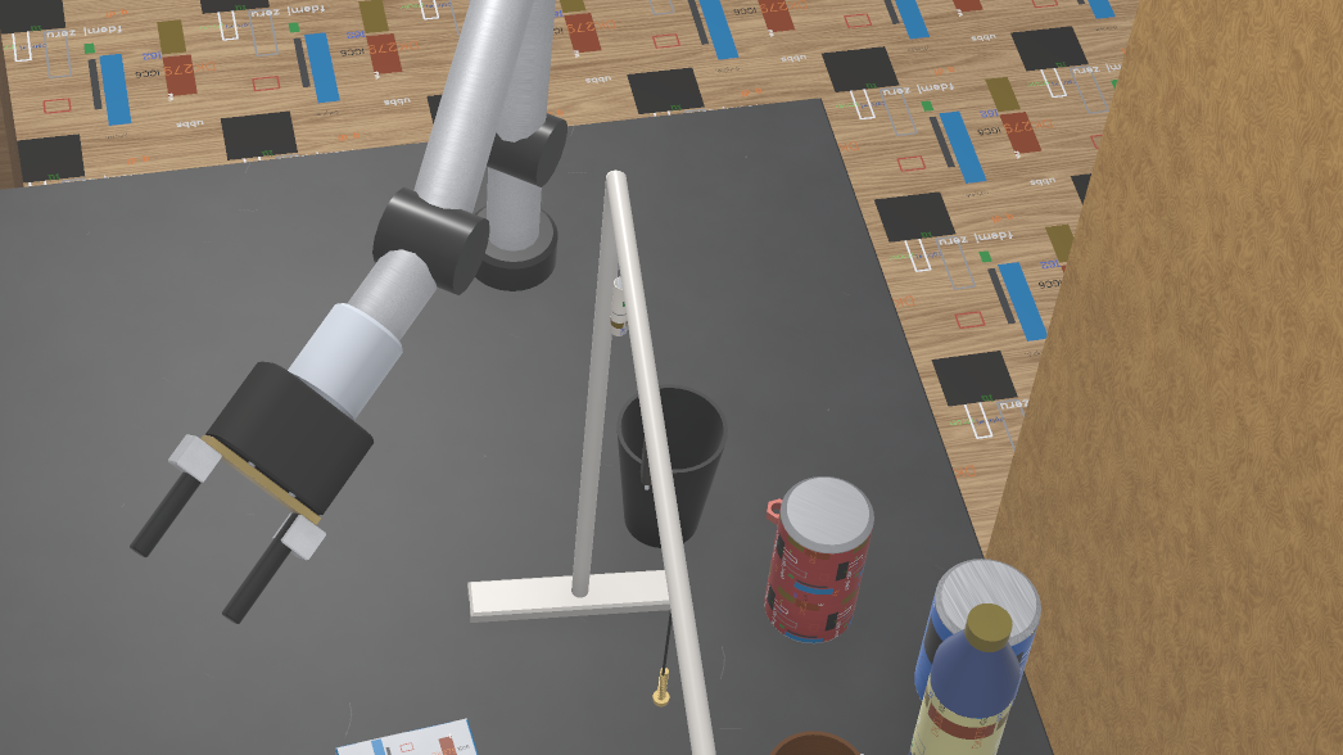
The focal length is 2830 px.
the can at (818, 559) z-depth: 1.97 m
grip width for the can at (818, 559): 0.06 m
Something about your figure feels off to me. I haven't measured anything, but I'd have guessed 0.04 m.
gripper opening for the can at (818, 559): 0.06 m
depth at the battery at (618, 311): 1.69 m
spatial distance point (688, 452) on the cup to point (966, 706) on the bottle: 0.32 m
